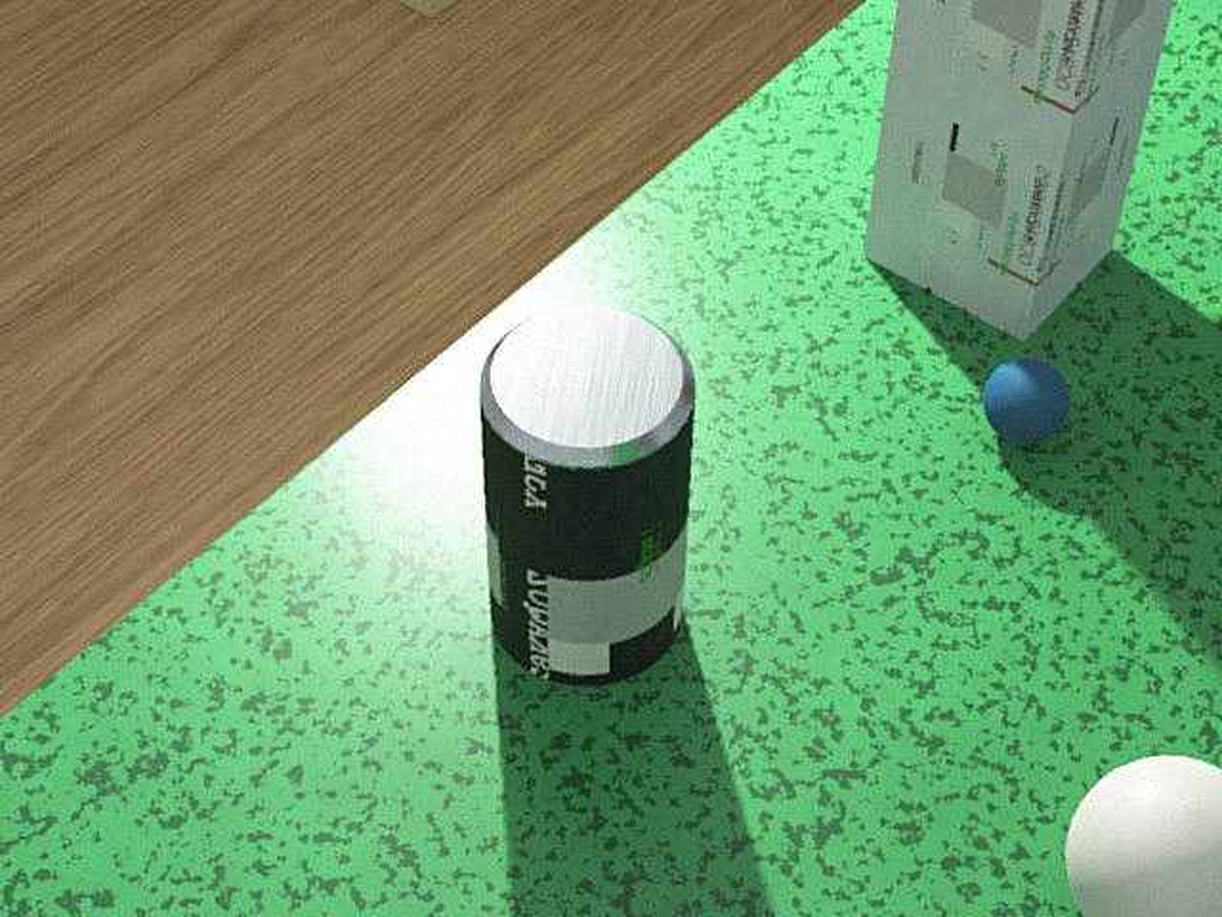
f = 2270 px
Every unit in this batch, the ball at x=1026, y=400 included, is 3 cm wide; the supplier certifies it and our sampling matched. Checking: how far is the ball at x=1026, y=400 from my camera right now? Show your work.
Physical size ~ 3.0 cm (from the question)
Edges: (984, 400), (1070, 400)
Apparent size = 1070 - 984 = 86 px
Distance from the camera = focal length * physical size / apparent size = 2270 * 3.0 / 86 = 79.2 cm
